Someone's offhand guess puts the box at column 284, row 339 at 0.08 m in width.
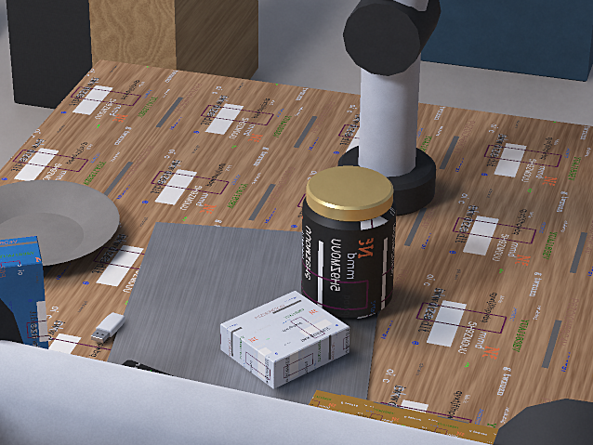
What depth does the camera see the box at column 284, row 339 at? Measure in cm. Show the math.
Actual size ≈ 9.1 cm
Opposite edges: (236, 361), (333, 317)
Size in the image = √((333 − 236)² + (361 − 317)²) = 107 px
Focal length ≈ 1710 px
Depth = focal length × actual size ÷ size in the image = 1710 × 9.1 ÷ 107 = 145.4 cm
